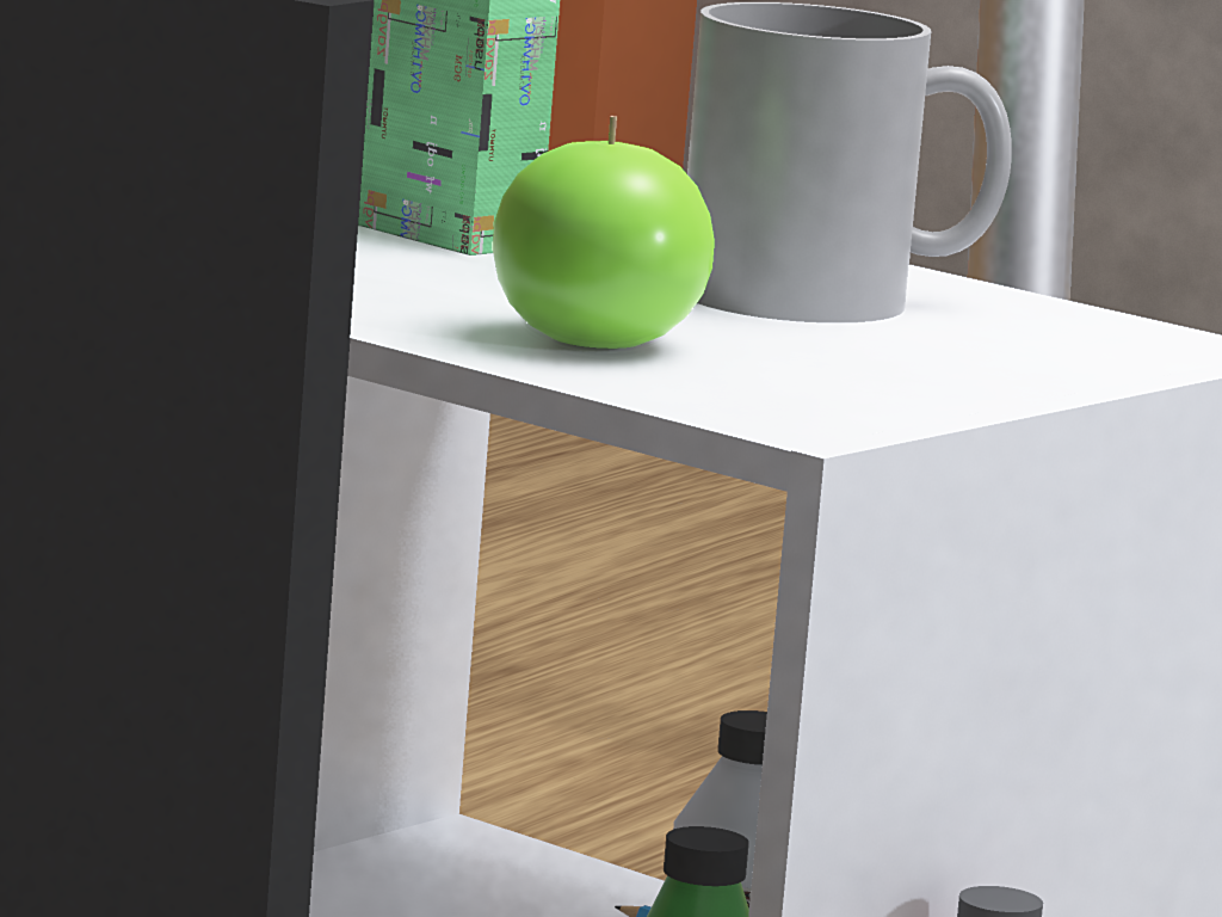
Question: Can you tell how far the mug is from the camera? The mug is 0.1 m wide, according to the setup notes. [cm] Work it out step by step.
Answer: Actual span = 10.0 cm, as given
Edge pixels: (688, 153), (1007, 180)
Apparent span = √((1007 − 688)² + (180 − 153)²) = 320 px
Focal length ≈ 5250 px
Distance from the camera = focal length × actual span / apparent span = 5250 × 10.0 / 320 = 164.1 cm
